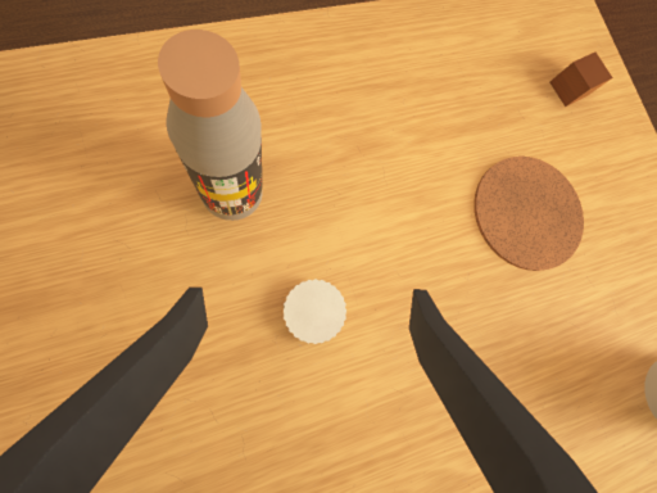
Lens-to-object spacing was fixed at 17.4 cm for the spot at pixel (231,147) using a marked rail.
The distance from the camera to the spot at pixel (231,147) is 17.4 cm.
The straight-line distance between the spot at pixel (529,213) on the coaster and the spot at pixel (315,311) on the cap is 20.1 cm.
